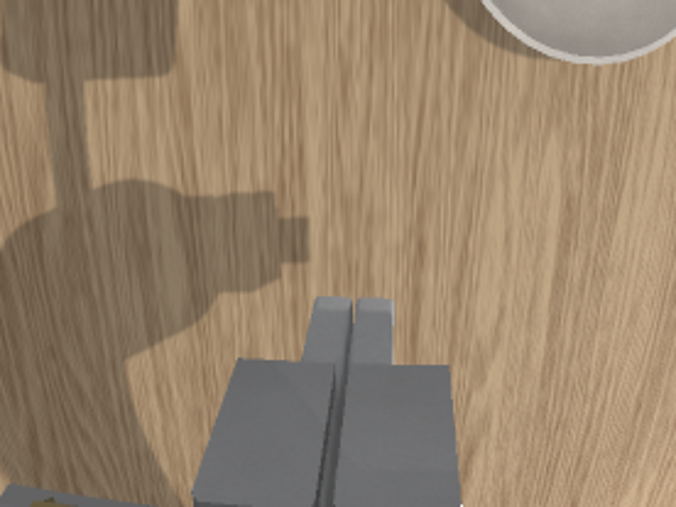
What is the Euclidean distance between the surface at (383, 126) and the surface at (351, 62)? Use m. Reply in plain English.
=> roughly 0.031 m
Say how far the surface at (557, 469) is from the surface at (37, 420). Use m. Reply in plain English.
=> 0.288 m
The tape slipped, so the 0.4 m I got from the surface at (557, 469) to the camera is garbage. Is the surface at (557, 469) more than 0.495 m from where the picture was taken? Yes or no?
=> No
